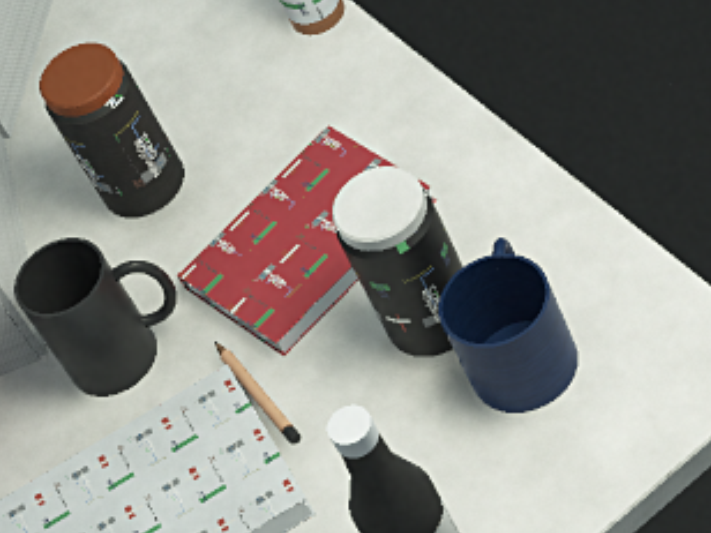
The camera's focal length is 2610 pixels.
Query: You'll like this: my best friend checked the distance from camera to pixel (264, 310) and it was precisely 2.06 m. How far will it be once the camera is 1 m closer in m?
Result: 1.06 m
